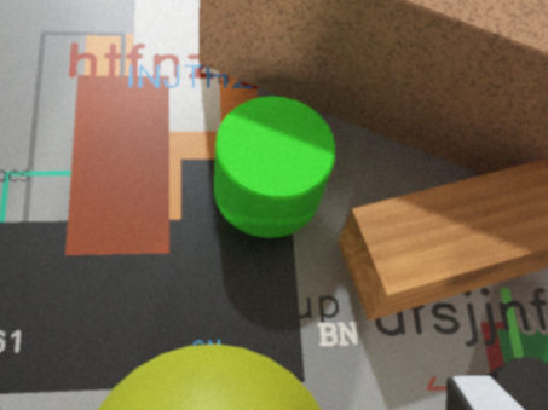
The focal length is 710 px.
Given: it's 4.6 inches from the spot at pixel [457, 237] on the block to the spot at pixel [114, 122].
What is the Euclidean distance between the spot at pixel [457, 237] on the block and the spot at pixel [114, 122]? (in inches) 4.6
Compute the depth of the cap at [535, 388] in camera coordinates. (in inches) 7.1
